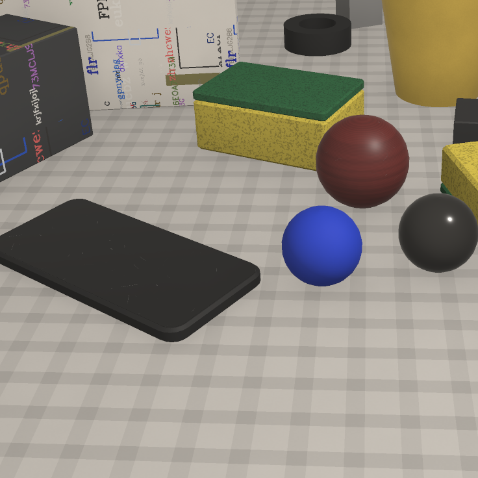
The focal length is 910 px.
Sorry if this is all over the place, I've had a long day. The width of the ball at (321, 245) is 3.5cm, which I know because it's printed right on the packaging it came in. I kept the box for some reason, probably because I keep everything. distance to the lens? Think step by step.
Real span ≈ 3.5 cm, as given
Opposite edges: (282, 245), (362, 245)
Apparent span = 362 - 282 = 80 px
Depth = focal length × real span / apparent span = 910 × 3.5 / 80 = 39.8 cm
